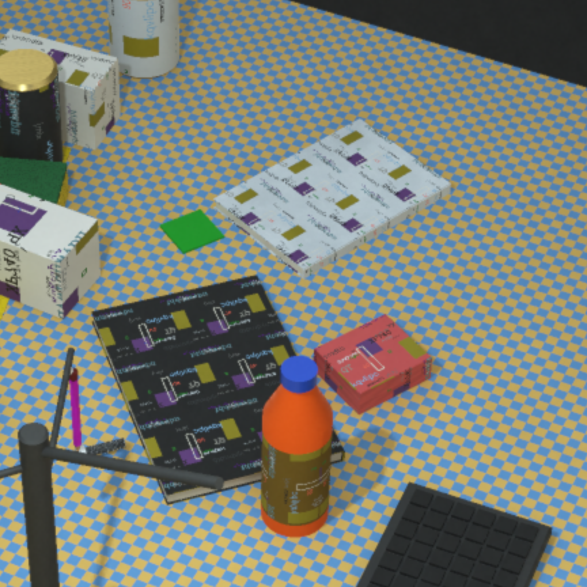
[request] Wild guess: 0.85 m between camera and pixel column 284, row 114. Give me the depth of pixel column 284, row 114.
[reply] Maybe 2.37 m.
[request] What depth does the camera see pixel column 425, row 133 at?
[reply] It's 2.35 m away.
